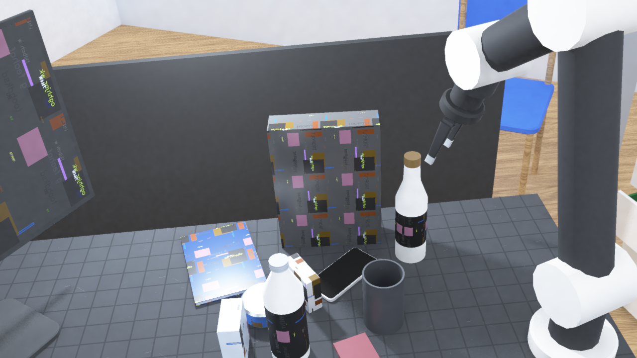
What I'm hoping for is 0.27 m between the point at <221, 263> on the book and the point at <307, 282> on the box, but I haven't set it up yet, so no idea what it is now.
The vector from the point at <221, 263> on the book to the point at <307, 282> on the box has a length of 0.232 m.
